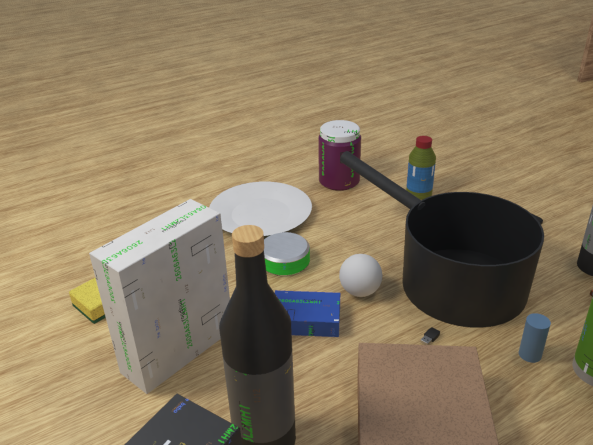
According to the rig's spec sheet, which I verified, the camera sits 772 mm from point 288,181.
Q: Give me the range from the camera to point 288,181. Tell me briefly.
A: Point 288,181 is at a depth of 772 mm.
